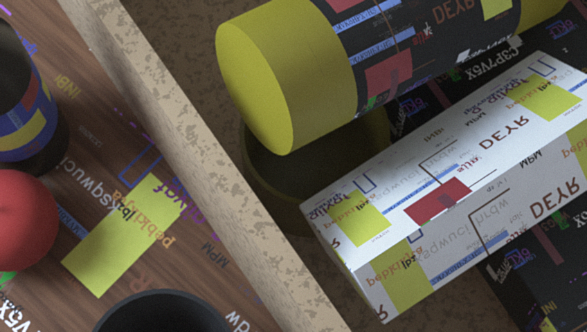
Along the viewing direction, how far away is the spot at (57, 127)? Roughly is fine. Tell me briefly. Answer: I'd say 72 cm.
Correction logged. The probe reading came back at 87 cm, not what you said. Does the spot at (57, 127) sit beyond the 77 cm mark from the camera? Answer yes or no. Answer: Yes.
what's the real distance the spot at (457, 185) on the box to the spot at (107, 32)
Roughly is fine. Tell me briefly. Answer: 25 cm
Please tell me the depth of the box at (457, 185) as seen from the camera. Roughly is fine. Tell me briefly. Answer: 70 cm.
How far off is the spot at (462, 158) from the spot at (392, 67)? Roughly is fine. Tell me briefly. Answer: I get 8 cm.
